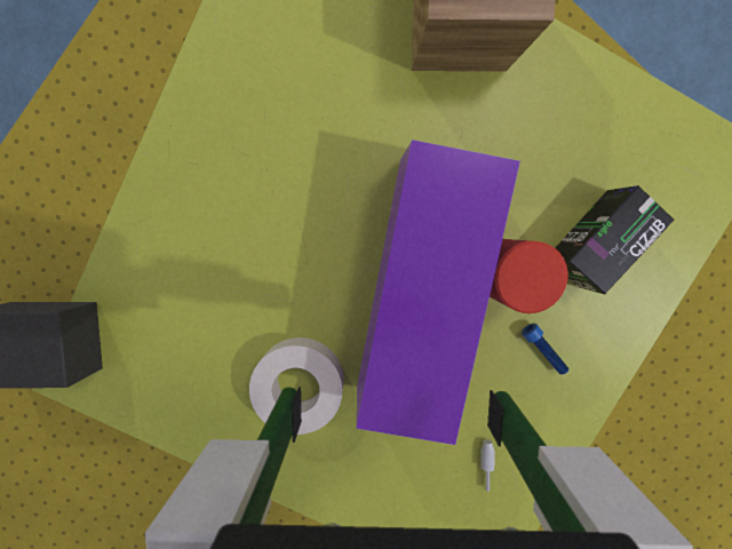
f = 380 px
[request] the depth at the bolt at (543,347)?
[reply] 261 millimetres
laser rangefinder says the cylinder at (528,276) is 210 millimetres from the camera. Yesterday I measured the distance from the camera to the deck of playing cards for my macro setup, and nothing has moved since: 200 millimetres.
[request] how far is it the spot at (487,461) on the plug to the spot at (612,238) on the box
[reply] 171 millimetres
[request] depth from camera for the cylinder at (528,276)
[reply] 210 millimetres
